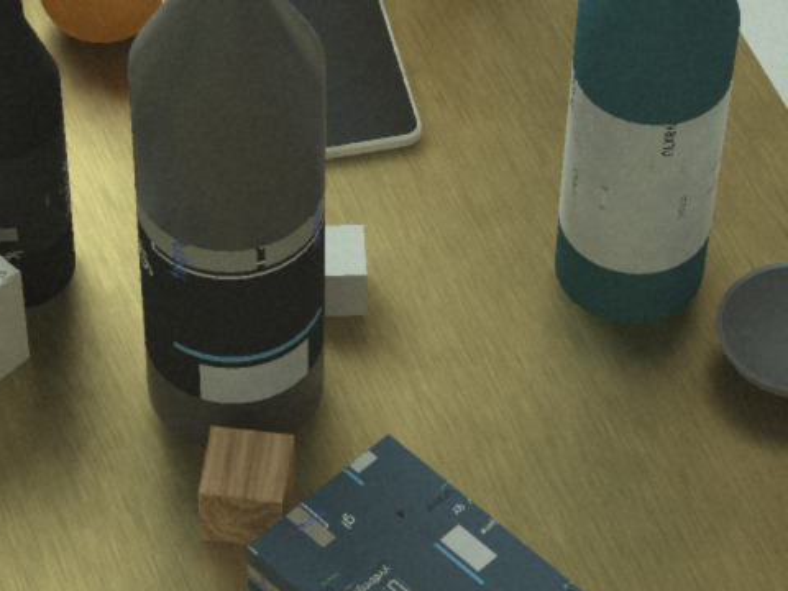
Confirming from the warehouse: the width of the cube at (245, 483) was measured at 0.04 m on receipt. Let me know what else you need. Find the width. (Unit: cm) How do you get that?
Physical size: about 4.0 cm (from the question)
No estimate is needed, so the answer is 4.0 cm.
